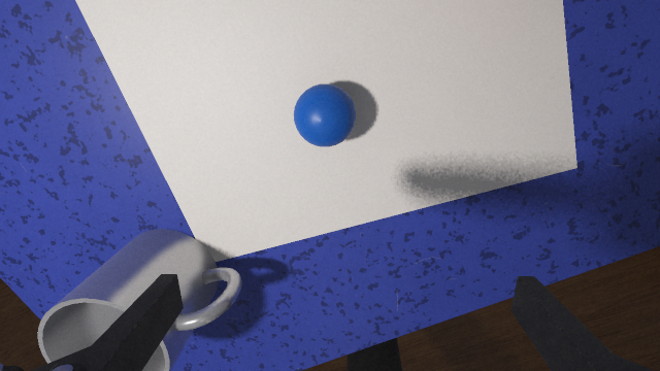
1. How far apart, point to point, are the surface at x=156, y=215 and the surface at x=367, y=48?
approx. 0.206 metres
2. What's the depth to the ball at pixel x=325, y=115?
approx. 0.204 metres
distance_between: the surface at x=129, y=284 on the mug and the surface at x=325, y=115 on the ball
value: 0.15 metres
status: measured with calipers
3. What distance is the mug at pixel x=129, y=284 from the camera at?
approx. 0.203 metres
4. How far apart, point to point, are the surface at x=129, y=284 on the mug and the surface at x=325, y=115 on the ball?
0.15 metres
